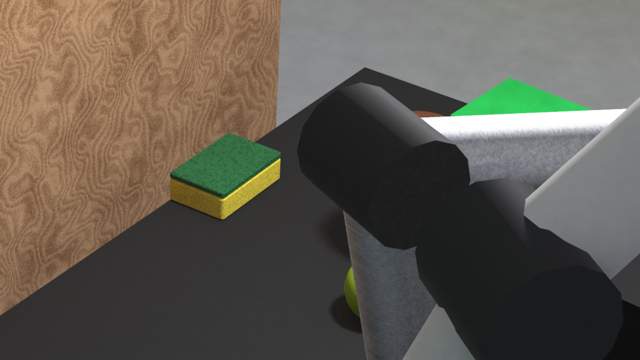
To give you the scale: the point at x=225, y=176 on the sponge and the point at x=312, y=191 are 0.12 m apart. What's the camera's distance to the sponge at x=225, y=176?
2.34 m

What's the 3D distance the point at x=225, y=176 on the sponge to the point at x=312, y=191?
0.12 m

